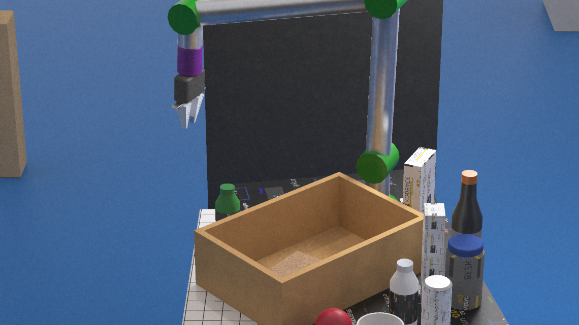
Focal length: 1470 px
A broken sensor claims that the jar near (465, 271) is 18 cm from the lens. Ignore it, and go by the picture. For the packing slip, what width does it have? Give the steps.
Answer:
Depth: about 276.7 cm
Edges: (445, 271), (483, 273)
Size in the image = sqrt((483 - 445)^2 + (273 - 271)^2) = 38 px
Physical size = depth * size in the image / focal length = 276.7 * 38 / 1470 = 7.2 cm
